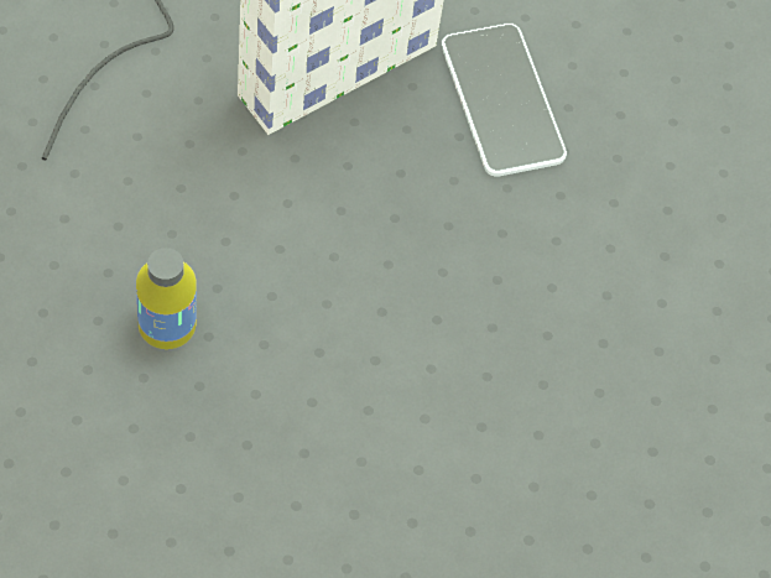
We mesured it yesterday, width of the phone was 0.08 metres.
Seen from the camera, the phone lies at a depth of 1.99 metres.
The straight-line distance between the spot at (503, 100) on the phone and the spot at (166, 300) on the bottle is 0.42 metres.
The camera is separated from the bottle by 1.79 metres.
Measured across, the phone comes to 0.08 metres.
